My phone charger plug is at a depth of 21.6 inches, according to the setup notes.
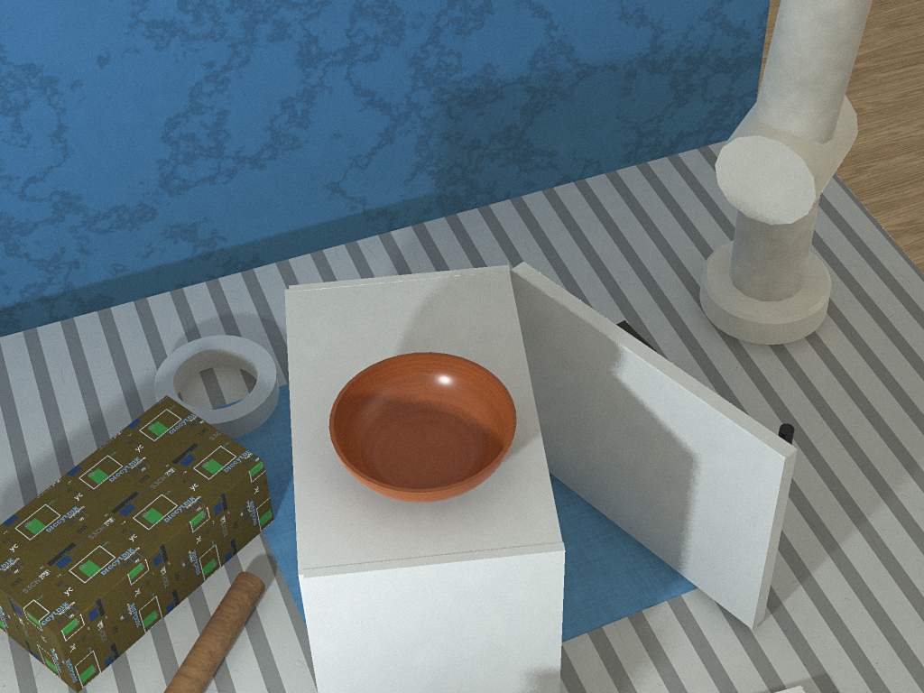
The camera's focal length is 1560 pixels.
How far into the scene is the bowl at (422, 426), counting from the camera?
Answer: 43.5 inches
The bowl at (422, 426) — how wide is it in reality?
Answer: 5 inches
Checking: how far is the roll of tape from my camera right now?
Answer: 56.6 inches
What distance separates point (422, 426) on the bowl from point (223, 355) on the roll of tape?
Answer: 15.3 inches
